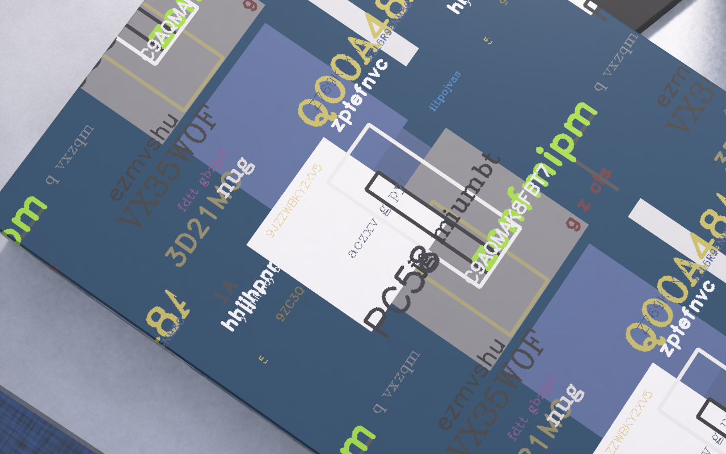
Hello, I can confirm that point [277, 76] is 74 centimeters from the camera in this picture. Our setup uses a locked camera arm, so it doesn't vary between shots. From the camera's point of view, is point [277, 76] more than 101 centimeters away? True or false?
False

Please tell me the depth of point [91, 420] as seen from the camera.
78 centimeters

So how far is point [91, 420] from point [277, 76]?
20 centimeters

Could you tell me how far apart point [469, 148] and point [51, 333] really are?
24 centimeters

